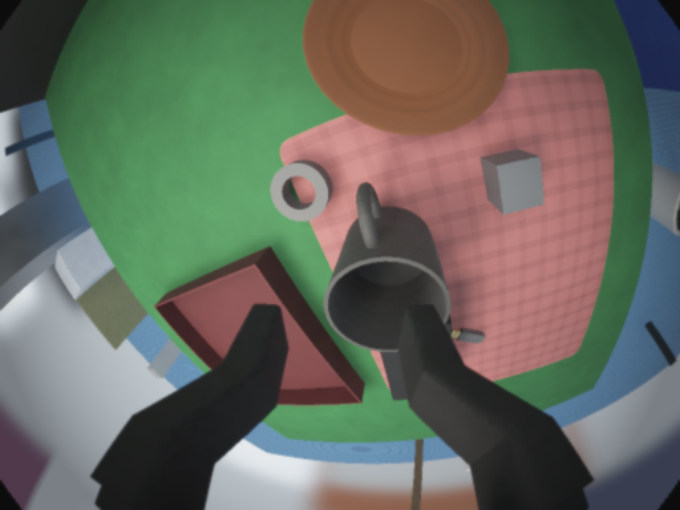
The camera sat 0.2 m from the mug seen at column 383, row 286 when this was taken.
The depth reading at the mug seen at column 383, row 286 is 0.2 m.
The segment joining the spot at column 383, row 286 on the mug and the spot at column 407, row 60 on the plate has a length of 0.164 m.
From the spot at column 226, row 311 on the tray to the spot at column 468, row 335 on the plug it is 0.254 m.
